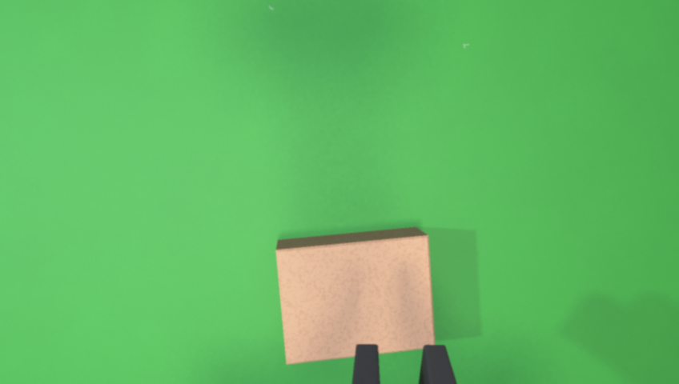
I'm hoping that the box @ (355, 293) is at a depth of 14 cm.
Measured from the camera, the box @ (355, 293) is 20 cm away.
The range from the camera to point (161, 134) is 21 cm.
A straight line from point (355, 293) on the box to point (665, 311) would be 16 cm long.
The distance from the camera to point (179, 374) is 22 cm.
